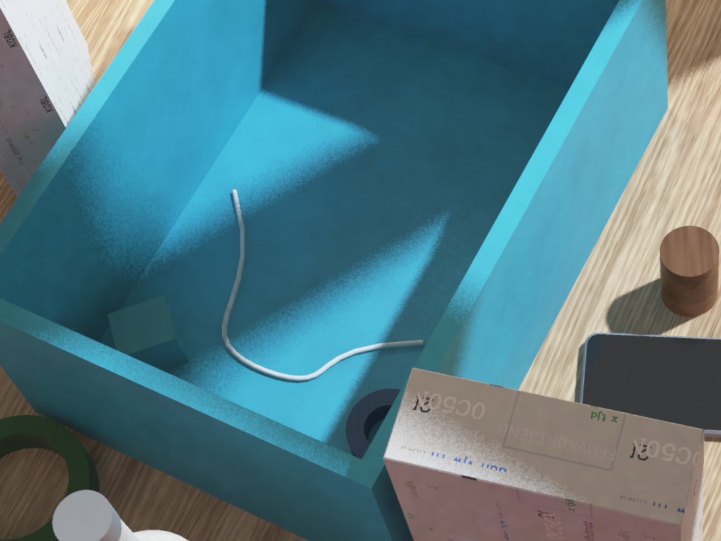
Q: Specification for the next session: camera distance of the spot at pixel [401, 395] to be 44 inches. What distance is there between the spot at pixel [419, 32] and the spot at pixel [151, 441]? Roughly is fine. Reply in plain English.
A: It comes to 15 inches.
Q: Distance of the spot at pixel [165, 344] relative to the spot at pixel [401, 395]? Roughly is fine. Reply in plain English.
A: Around 10 inches, point to point.
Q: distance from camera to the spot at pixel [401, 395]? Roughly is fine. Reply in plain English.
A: The spot at pixel [401, 395] sits about 40 inches away.
